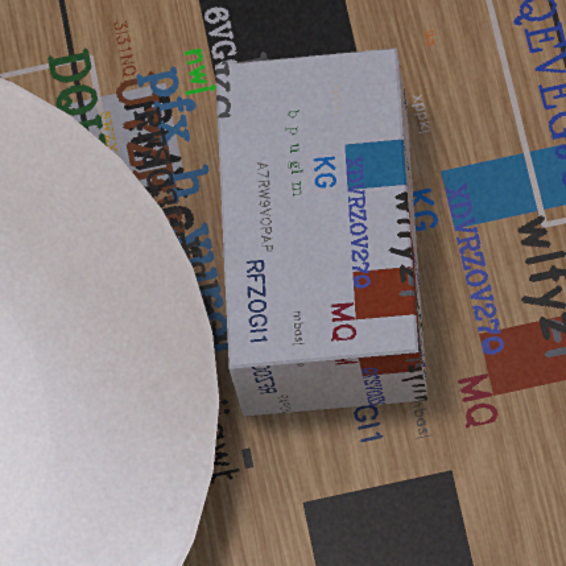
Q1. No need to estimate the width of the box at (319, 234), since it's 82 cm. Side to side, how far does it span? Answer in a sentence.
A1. About 5.7 cm, going by the photo. Is 82 cm a typo?

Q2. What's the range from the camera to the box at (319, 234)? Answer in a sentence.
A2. It's roughly 114.9 cm from the lens.

